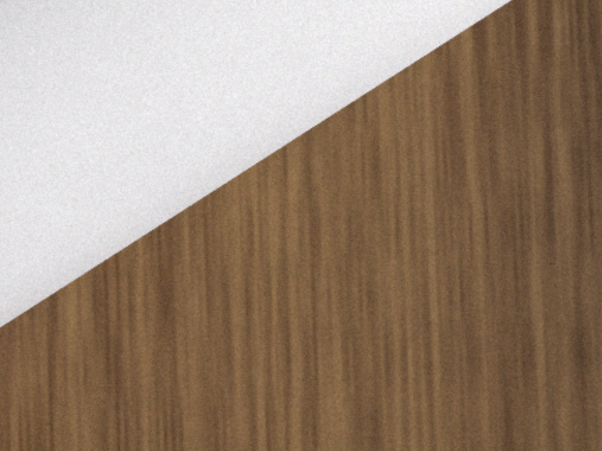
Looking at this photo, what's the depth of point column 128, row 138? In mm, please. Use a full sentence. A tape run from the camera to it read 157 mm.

In camera coordinates, point column 128, row 138 has a depth of 157 mm.

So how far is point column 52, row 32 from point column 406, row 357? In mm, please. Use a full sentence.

A straight line from point column 52, row 32 to point column 406, row 357 would be 396 mm long.

